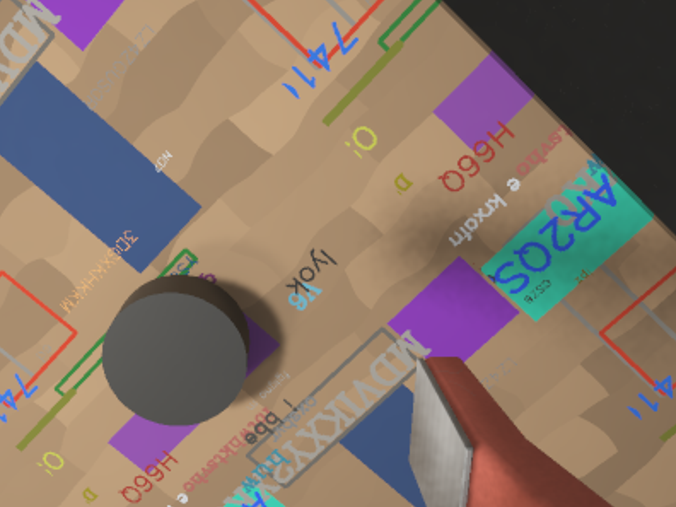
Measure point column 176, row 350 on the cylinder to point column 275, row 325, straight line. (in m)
0.043
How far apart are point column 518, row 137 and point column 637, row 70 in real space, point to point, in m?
0.796
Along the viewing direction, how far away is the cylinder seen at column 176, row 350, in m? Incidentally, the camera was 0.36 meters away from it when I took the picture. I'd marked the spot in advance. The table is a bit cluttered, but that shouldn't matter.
0.36
